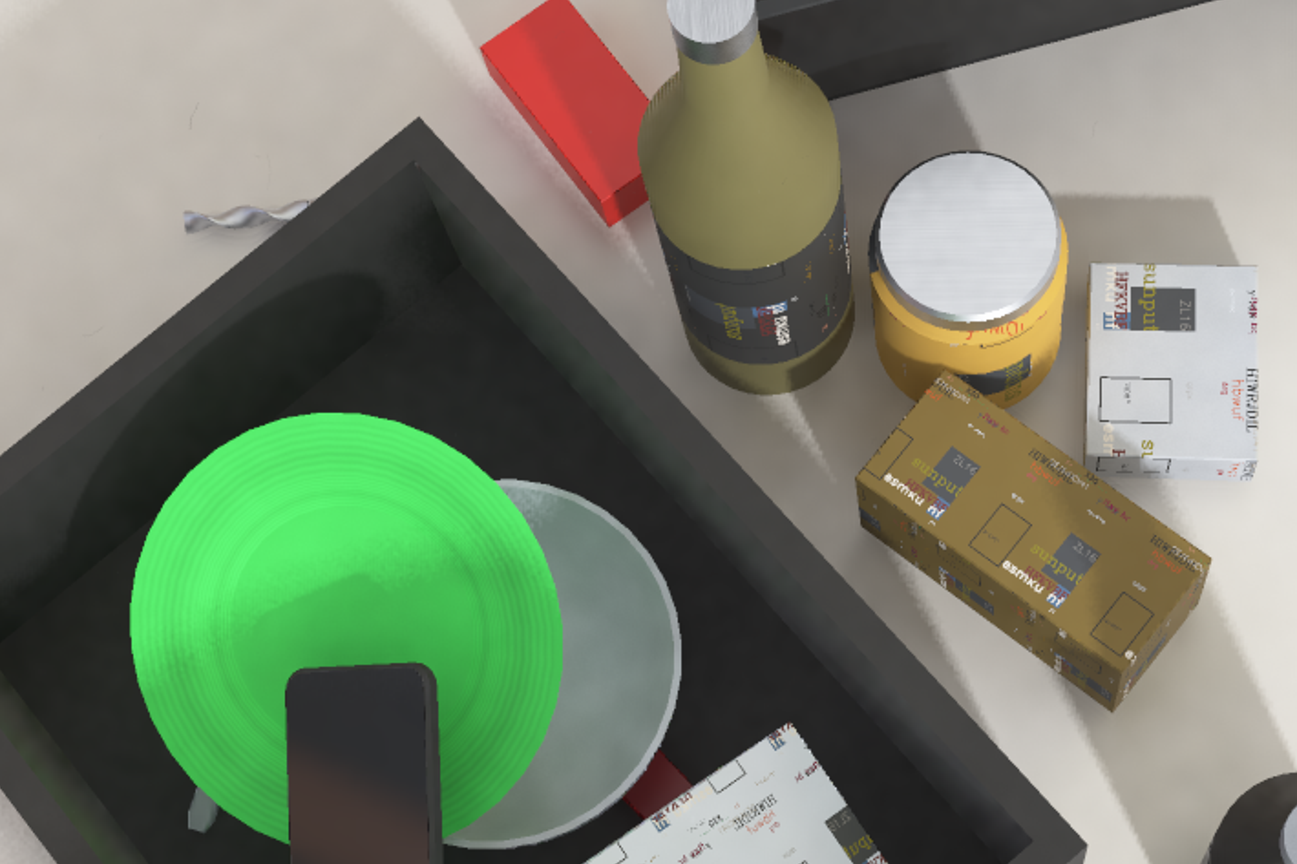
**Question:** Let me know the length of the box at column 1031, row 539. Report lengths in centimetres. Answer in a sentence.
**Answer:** The true length of the box at column 1031, row 539, not its pixel size, is 13.8 centimeters.

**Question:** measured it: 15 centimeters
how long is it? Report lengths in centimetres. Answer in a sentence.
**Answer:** The overall length of the box at column 1031, row 539 works out to 15 centimeters.

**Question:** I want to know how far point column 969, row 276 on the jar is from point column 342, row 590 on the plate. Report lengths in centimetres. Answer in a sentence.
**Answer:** A straight line from point column 969, row 276 on the jar to point column 342, row 590 on the plate would be 30.3 centimeters long.

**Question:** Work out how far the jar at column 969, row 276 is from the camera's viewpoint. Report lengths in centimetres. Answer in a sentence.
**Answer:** Relative to the camera, the jar at column 969, row 276 sits at a depth of 119.1 centimeters.

